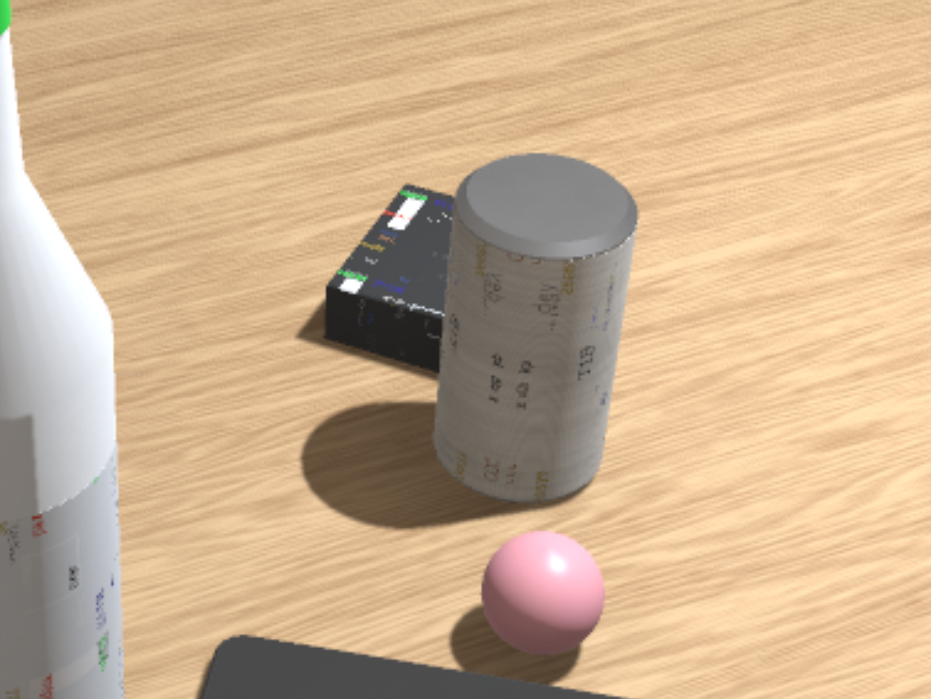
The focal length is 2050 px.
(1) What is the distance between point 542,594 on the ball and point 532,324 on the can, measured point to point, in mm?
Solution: 97
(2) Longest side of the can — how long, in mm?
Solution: 132
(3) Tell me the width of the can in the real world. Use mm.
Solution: 64
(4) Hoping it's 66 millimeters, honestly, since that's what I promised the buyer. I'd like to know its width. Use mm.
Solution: 64
